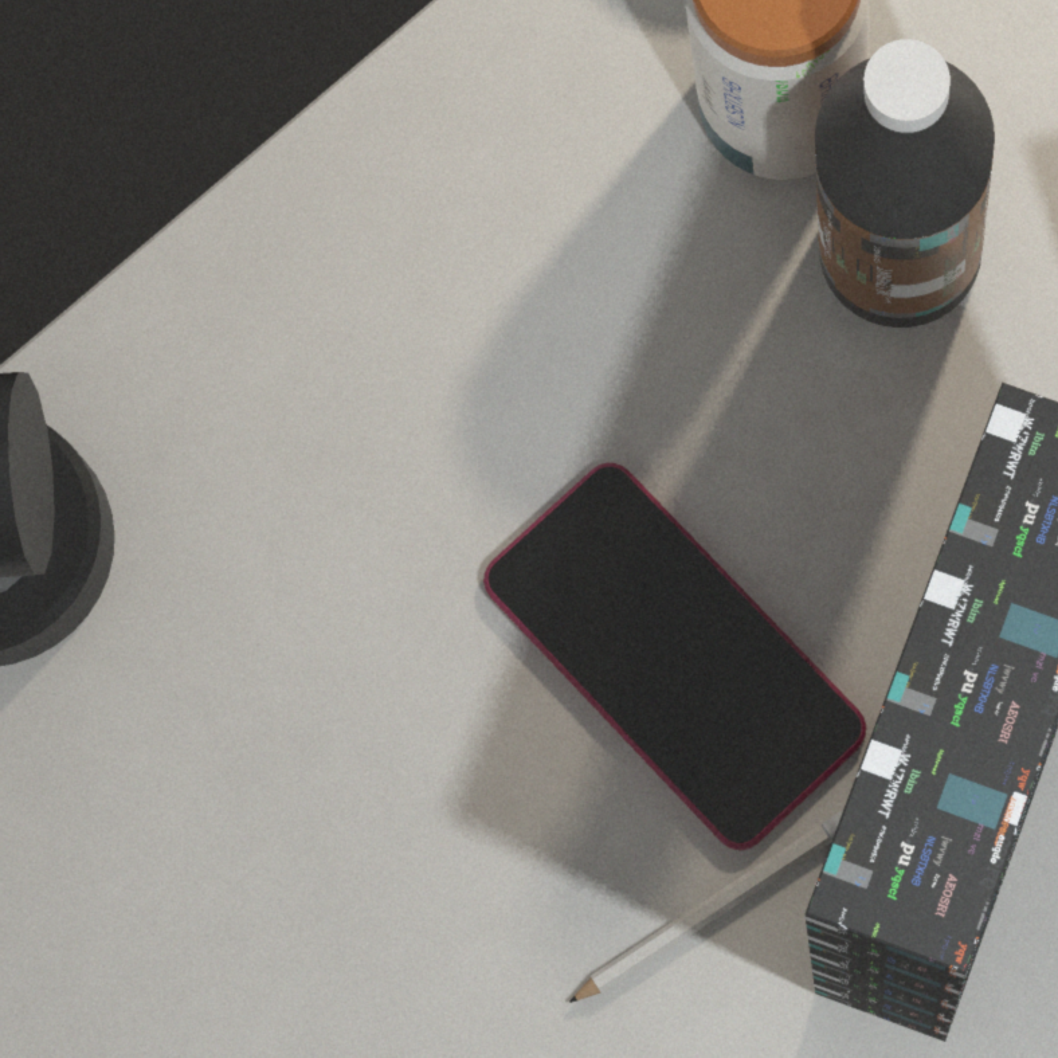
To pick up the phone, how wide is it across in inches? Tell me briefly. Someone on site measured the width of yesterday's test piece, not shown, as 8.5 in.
The phone: about 2.9 in.
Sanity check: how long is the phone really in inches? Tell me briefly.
6 in, roughly.
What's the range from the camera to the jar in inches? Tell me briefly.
About 52.5 in from the camera.
